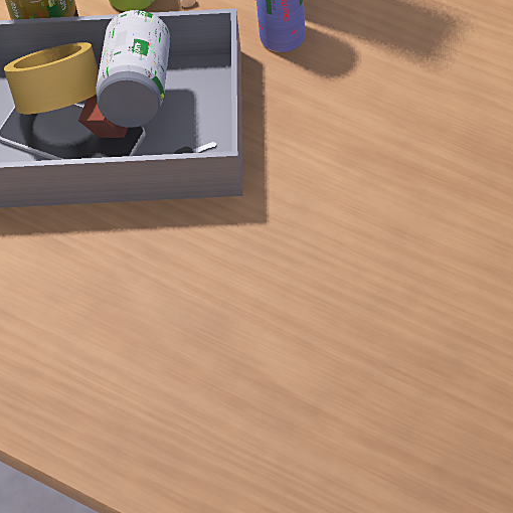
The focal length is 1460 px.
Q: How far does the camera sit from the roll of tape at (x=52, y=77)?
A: 1.53 meters
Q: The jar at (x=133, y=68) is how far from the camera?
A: 1.49 meters
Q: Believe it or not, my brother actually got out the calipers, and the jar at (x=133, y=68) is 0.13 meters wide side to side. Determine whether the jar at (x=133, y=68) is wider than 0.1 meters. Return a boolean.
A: true
